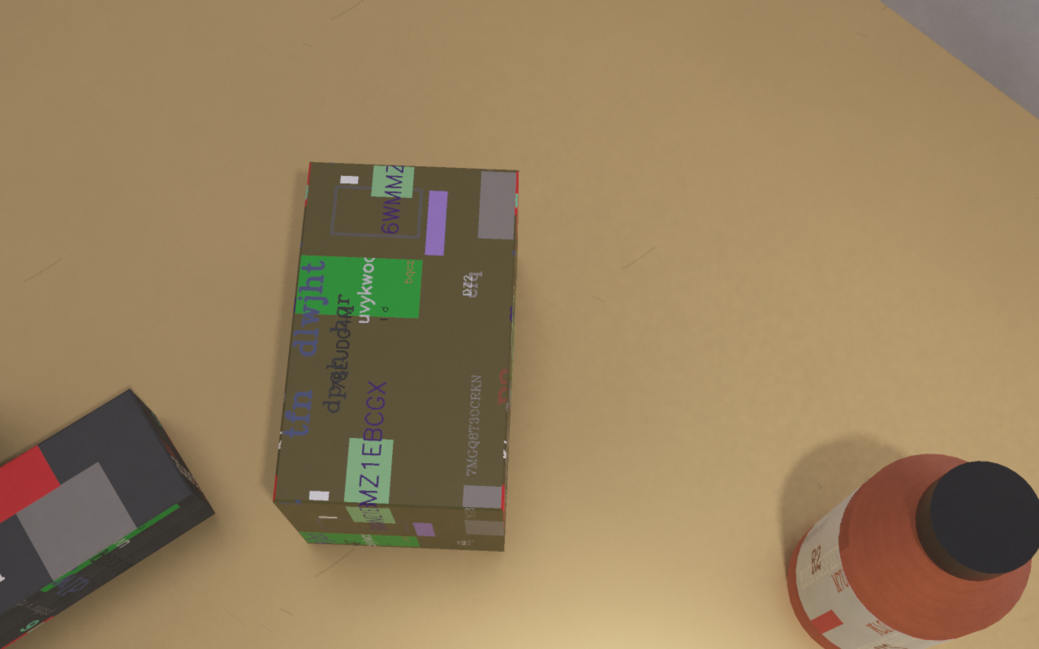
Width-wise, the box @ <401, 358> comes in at 7.1 centimeters.
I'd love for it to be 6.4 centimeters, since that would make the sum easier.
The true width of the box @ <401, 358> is 7.1 centimeters.
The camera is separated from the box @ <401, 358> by 40.2 centimeters.
